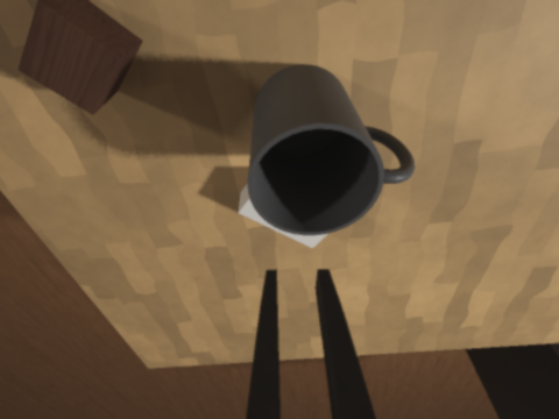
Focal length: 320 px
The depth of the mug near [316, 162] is 29 centimetres.
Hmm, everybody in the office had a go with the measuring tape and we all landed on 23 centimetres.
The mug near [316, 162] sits 23 centimetres from the camera.
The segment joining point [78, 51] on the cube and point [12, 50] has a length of 8 centimetres.
